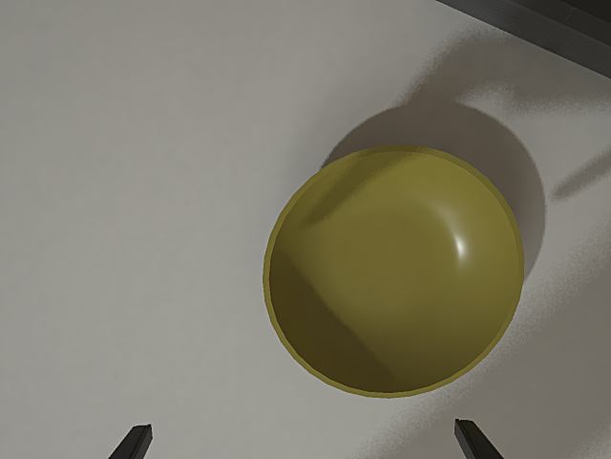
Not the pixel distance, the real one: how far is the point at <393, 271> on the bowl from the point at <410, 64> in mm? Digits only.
105

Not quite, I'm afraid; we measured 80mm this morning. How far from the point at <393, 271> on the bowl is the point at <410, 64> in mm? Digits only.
80

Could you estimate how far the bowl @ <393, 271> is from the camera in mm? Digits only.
188

